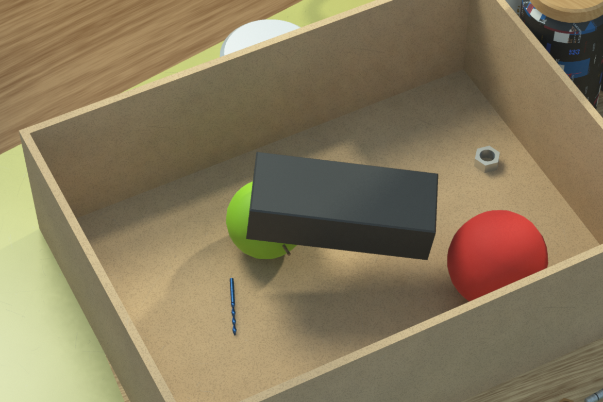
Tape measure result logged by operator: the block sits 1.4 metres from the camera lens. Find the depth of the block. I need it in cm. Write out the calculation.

Depth ≈ 140.0 cm, as given
No estimate is needed, so the answer is 140.0 cm.
